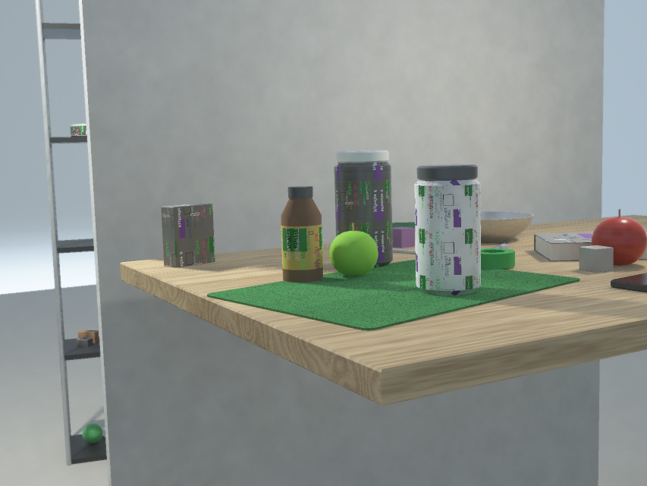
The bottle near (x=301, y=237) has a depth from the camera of 96 cm.
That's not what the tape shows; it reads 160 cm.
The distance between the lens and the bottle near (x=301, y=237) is 160 cm.
